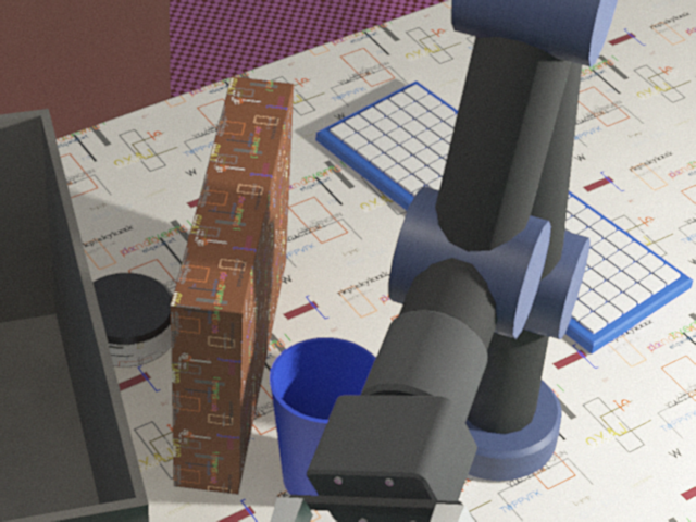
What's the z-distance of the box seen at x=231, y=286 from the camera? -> 134.6 centimetres
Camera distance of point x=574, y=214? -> 170.6 centimetres
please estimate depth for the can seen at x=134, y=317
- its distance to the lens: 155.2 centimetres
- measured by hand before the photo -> 155.2 centimetres
